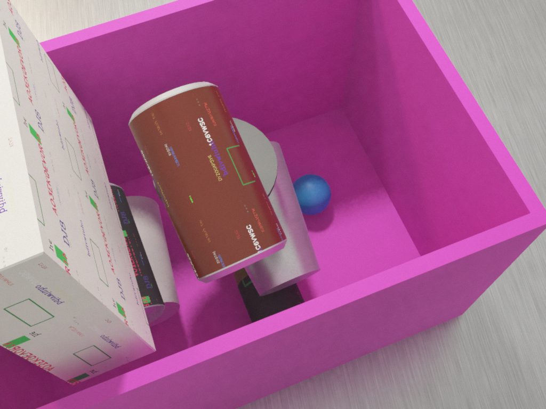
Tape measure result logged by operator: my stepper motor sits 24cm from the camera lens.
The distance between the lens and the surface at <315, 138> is 69cm.
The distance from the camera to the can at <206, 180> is 41cm.
